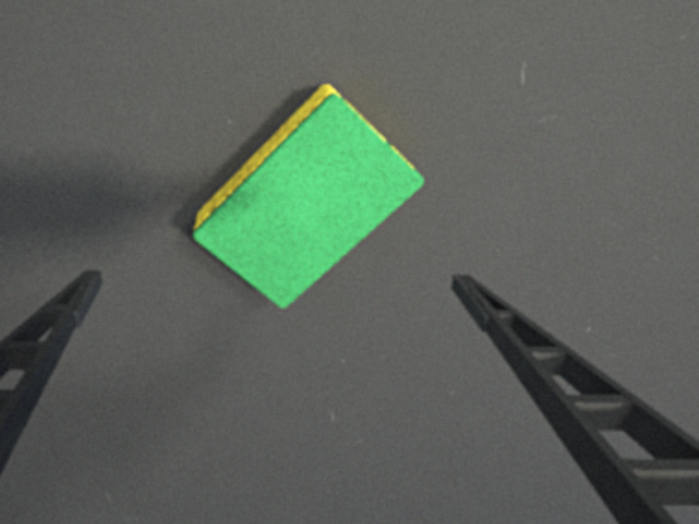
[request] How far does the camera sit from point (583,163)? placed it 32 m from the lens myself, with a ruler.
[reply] That 32 m doesn't fit this picture. I'd estimate 31.8 centimetres.
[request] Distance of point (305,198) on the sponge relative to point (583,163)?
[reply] That's roughly 16.8 centimetres.
